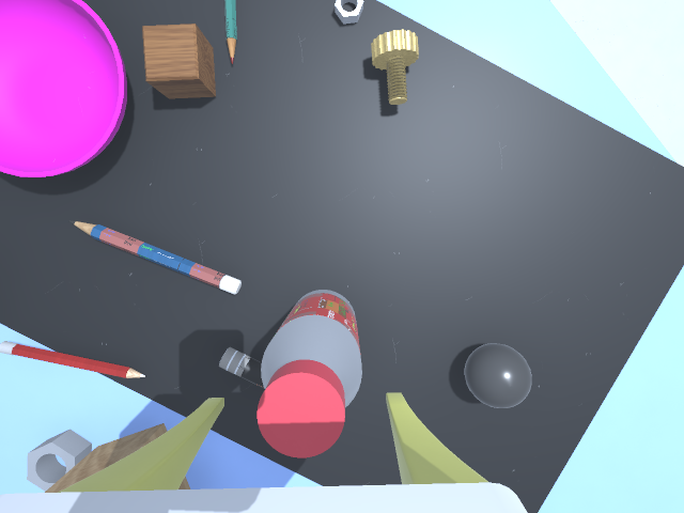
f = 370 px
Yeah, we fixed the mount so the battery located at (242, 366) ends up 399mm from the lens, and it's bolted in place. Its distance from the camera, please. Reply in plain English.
According to the information above, 399mm.
